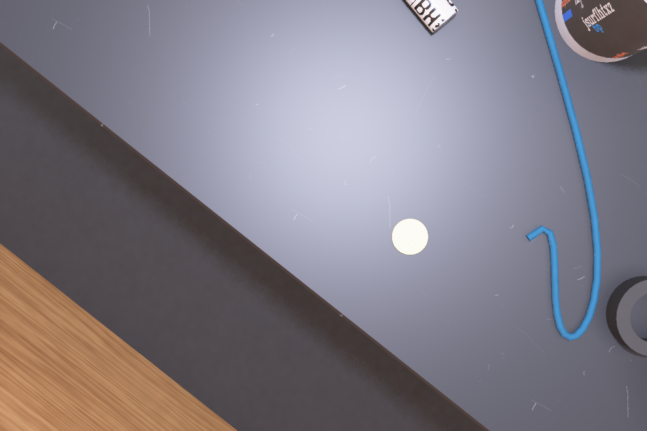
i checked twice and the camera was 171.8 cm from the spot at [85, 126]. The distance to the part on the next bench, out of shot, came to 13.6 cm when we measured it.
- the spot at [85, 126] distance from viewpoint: 171.8 cm
